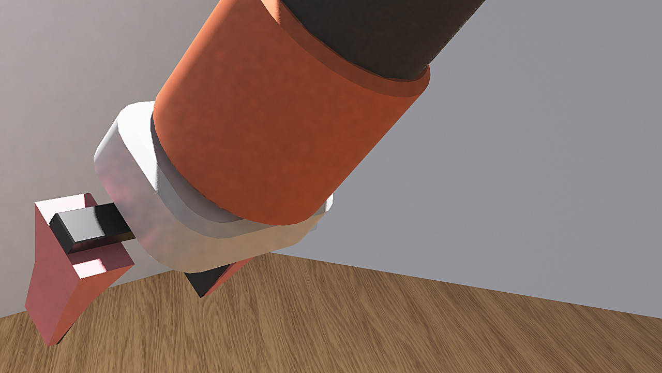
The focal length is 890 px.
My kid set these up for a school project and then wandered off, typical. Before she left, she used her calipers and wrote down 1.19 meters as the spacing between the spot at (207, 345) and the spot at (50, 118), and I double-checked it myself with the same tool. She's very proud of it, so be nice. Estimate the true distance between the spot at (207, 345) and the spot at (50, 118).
1.19 meters

